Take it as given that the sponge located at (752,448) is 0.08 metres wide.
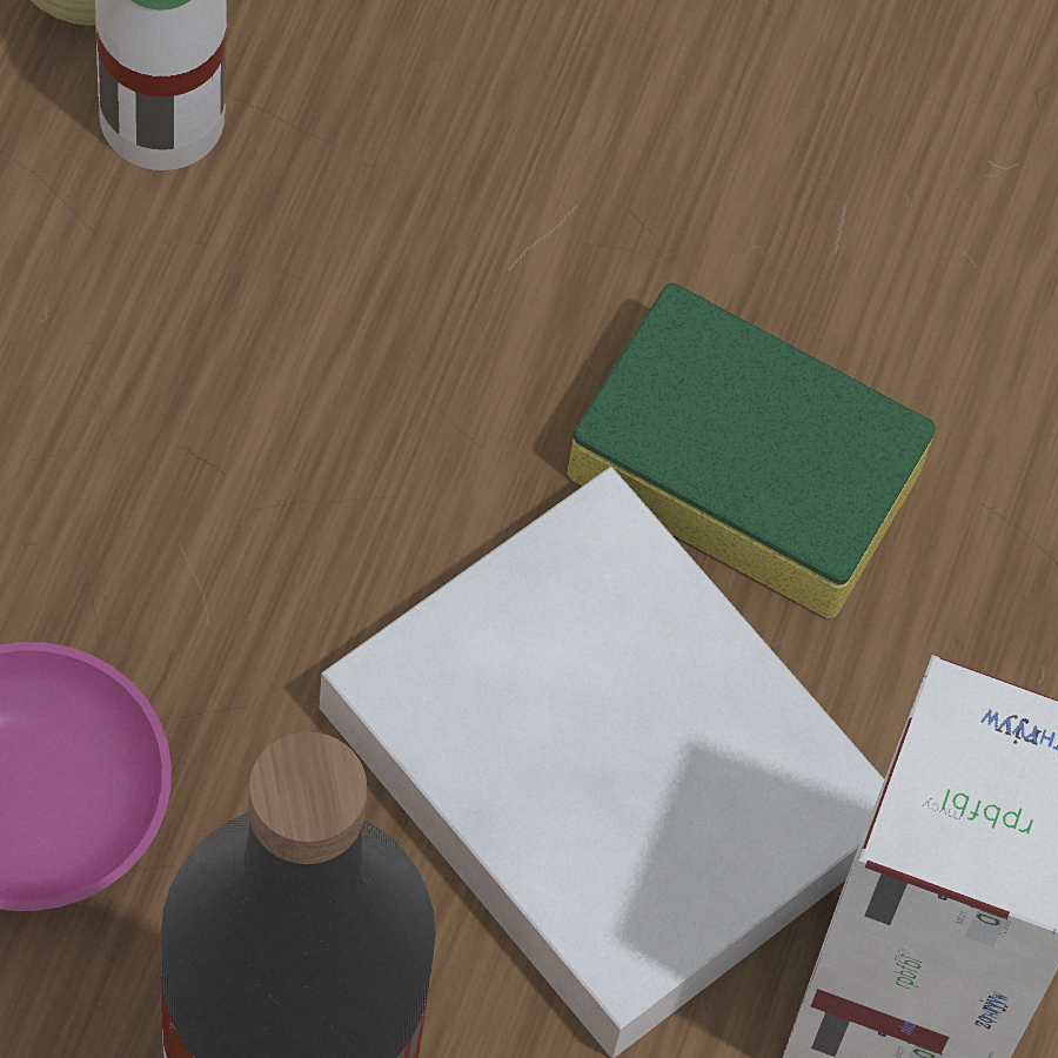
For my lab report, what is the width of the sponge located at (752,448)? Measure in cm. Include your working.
Real size = 8.0 cm (given)
There's nothing to calculate: the width is 8.0 cm.
